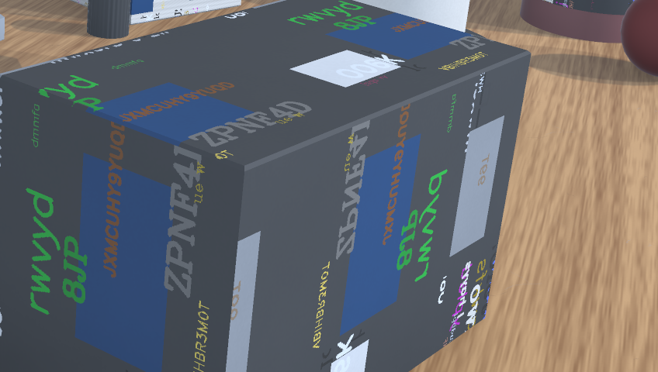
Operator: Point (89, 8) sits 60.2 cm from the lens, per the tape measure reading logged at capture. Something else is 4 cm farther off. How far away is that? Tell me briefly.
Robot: That comes to 64.2 cm.
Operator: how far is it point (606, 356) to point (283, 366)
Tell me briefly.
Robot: Straight line: 11.8 cm.
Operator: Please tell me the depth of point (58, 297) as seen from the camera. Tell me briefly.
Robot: It's 31 cm away.
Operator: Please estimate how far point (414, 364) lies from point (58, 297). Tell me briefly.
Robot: I get 10.3 cm.
